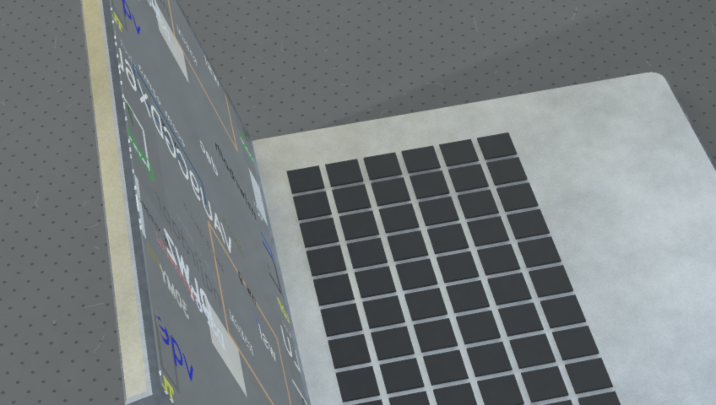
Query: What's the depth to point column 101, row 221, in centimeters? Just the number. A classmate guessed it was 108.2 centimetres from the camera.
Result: 77.3
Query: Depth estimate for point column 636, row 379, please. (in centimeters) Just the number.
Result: 66.3
